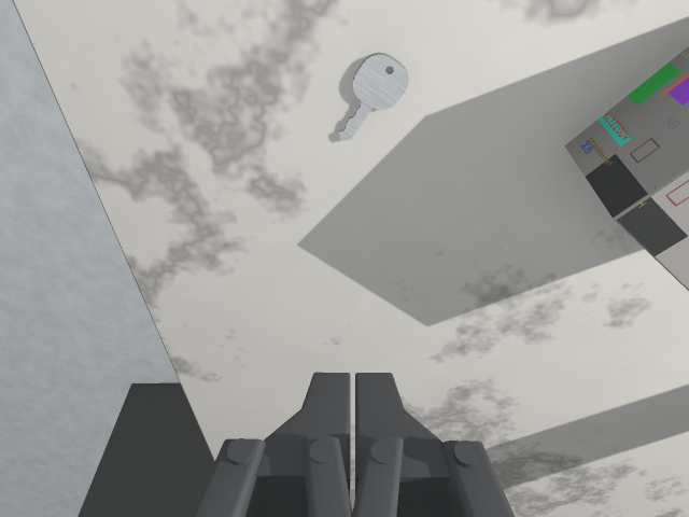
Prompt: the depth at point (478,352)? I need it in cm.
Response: 39

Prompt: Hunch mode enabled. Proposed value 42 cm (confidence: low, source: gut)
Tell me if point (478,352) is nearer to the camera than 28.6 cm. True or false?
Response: false

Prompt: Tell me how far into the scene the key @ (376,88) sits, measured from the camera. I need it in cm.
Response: 25.2

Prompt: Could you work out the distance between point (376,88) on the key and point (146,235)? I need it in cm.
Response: 17.3

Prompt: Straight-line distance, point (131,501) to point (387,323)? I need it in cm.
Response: 154.2

